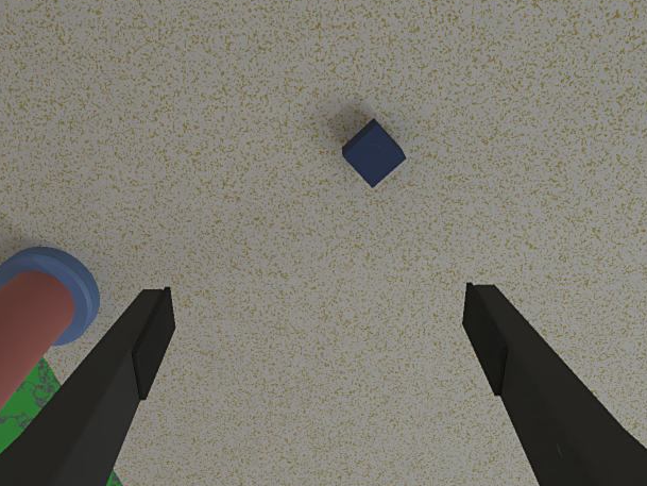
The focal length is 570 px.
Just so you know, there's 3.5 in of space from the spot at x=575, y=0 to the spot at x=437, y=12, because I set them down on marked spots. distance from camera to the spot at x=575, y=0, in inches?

14.8 in.

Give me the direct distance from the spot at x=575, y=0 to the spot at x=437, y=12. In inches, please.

3.5 in.

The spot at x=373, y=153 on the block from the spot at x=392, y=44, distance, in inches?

3 in.

